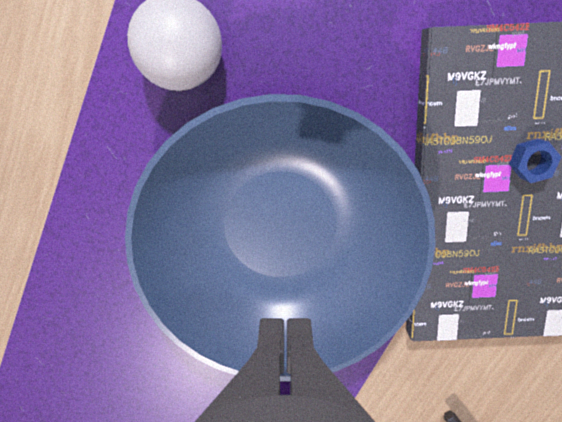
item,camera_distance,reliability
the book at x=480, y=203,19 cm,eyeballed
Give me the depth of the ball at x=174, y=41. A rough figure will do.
around 19 cm

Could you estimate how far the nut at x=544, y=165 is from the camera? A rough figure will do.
around 23 cm

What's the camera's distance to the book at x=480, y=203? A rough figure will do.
around 24 cm

